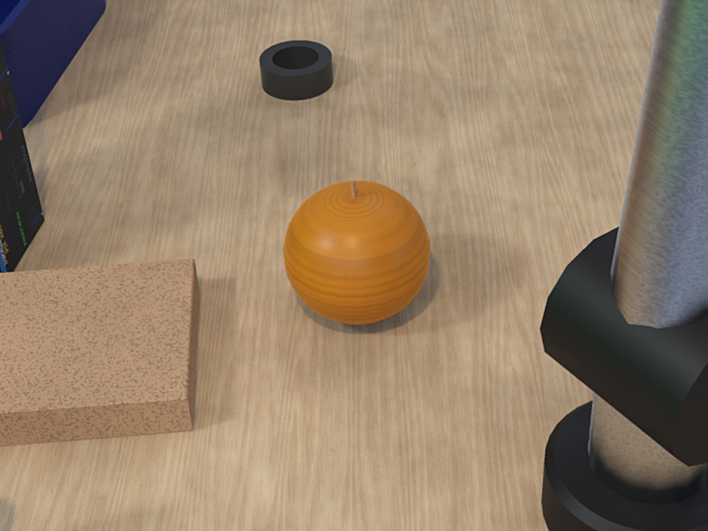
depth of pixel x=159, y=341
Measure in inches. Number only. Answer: 25
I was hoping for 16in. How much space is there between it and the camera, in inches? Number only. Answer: 25
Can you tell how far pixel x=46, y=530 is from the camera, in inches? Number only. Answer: 22.5
